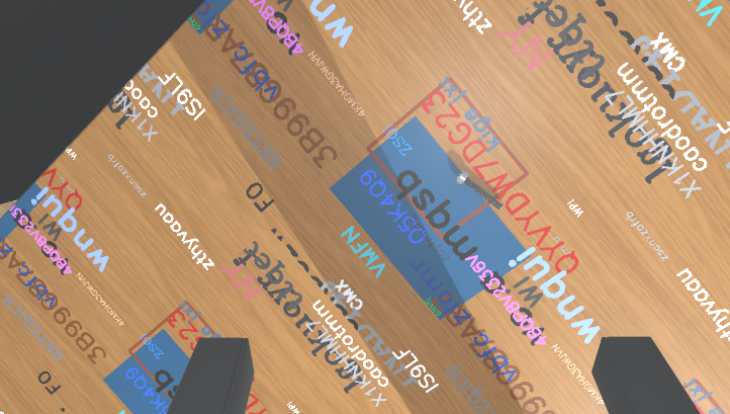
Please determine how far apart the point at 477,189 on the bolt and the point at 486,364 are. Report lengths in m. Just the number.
0.133
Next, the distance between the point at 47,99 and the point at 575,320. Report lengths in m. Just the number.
0.953
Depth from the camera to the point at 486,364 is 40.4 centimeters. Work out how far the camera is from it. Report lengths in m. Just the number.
0.404
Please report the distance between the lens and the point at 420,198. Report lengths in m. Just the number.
0.385
